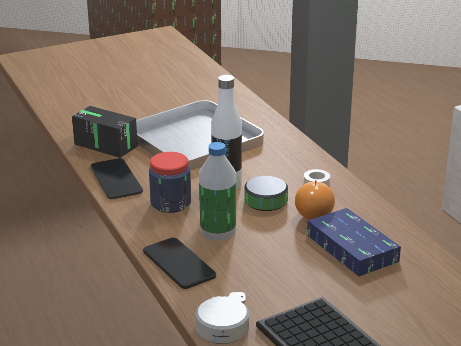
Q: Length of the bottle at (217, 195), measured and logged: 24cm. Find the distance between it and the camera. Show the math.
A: Real size ≈ 24.0 cm, as given
Edge pixels: (216, 142), (218, 240)
Apparent size = √((218 - 216)² + (240 - 142)²) = 98 px
Focal length ≈ 960 px
Depth = focal length × real size / apparent size = 960 × 24.0 / 98 = 235.1 cm
